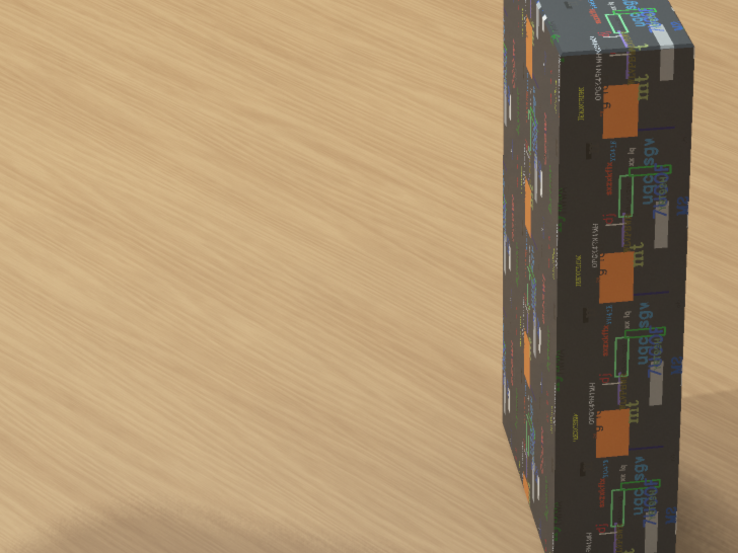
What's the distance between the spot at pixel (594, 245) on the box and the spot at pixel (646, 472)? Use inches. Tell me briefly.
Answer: approx 3.1 inches
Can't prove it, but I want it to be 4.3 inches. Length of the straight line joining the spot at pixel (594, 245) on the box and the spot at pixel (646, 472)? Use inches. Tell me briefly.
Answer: Estimated: 3.1 inches.
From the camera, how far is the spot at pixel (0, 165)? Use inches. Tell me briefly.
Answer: Around 42.7 inches.
